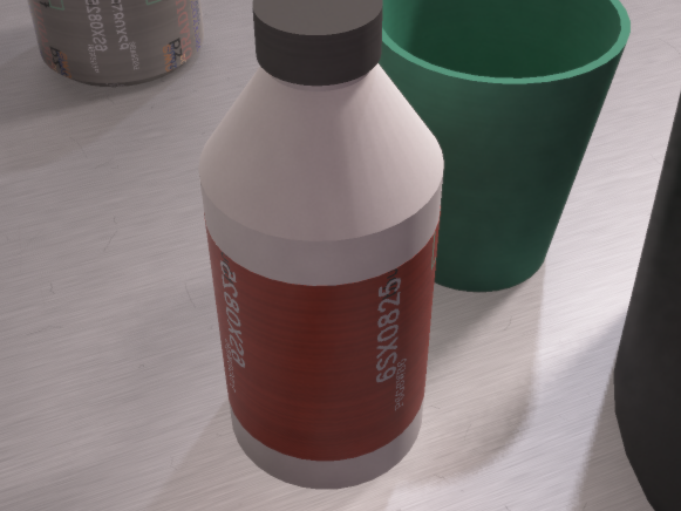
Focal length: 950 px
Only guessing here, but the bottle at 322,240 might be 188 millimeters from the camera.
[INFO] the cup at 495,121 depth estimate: 292 millimeters
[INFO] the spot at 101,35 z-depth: 436 millimeters
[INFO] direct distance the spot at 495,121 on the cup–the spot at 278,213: 97 millimeters
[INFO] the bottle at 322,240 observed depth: 225 millimeters
